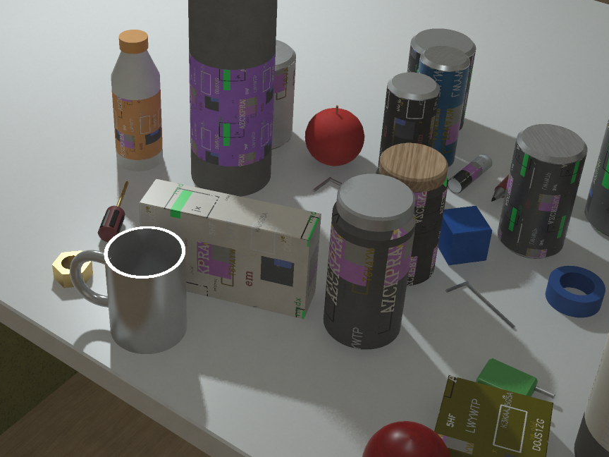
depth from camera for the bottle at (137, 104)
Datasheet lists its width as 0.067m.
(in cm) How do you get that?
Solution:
Physical size = 6.7 cm (given)
Edges: (112, 101), (160, 99)
Size in pixels = √((160 − 112)² + (101 − 99)²) = 48 px
Focal length ≈ 980 px
Distance from the camera = focal length × physical size ÷ size in pixels = 980 × 6.7 ÷ 48 = 136.8 cm
